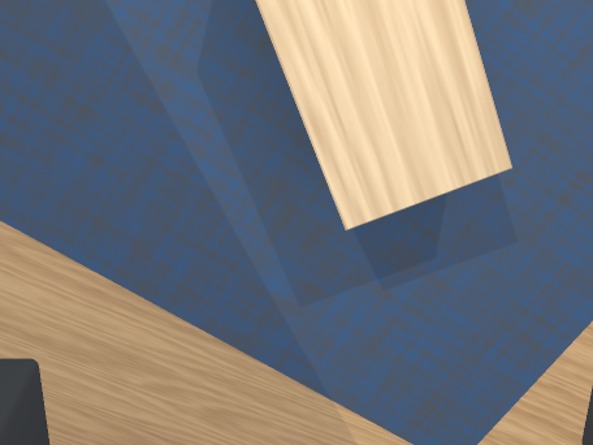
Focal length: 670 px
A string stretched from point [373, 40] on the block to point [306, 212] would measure 0.096 m.
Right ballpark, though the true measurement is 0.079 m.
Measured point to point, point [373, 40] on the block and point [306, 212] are 0.079 m apart.
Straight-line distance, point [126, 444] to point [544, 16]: 0.213 m.
